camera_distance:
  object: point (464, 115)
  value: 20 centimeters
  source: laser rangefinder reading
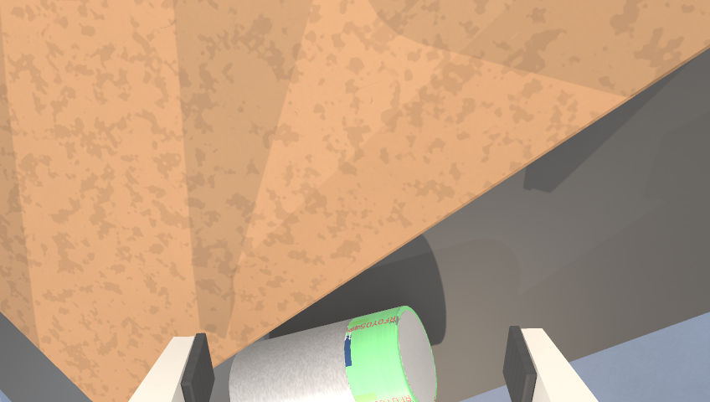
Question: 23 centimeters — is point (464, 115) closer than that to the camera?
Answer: yes

